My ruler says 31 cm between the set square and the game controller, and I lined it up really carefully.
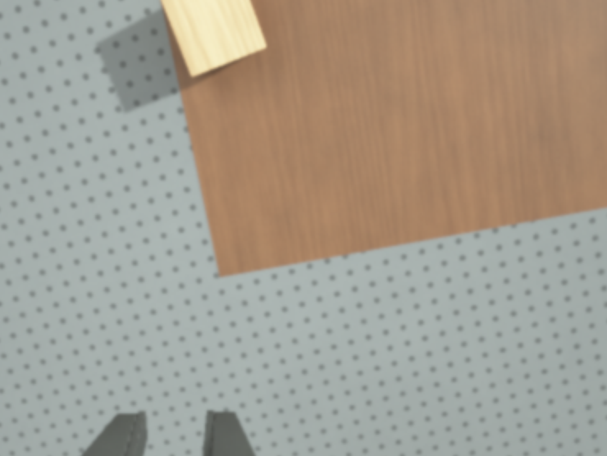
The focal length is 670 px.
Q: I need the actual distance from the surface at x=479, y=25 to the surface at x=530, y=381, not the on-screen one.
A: 16.4 cm
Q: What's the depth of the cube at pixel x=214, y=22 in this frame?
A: 24.1 cm
